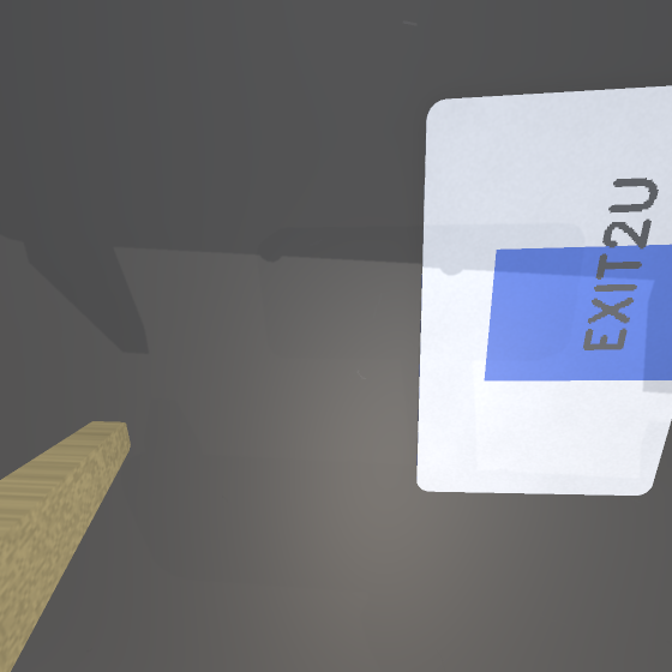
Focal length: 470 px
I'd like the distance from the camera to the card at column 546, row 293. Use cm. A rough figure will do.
About 9 cm
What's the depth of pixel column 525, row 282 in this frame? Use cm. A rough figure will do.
About 9 cm
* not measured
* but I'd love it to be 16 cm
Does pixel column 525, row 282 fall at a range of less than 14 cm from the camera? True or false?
True
